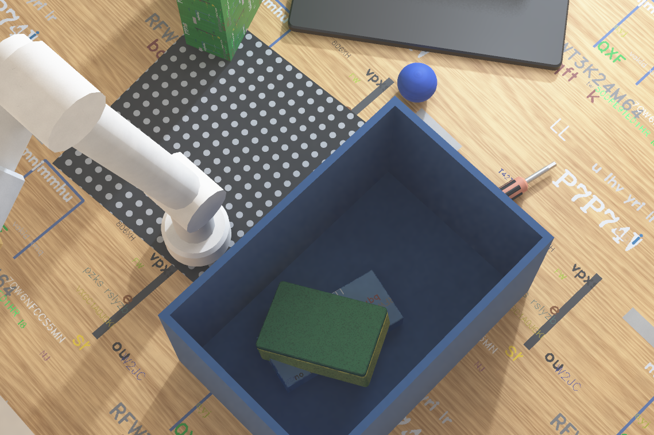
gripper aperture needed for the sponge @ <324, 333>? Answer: Around 8 cm.
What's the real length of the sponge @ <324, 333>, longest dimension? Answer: Around 12 cm.
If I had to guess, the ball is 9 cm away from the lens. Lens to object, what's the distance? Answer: Around 138 cm.
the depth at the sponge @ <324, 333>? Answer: Around 126 cm.
